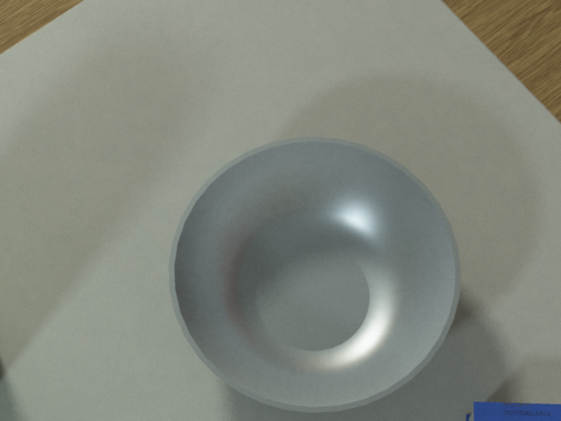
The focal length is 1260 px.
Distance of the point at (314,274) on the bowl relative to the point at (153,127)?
About 13.4 centimeters
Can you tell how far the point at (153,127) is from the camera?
About 75.5 centimeters
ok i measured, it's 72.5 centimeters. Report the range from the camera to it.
72.5 centimeters
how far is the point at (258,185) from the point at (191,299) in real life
About 7.4 centimeters
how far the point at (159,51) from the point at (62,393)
About 21 centimeters
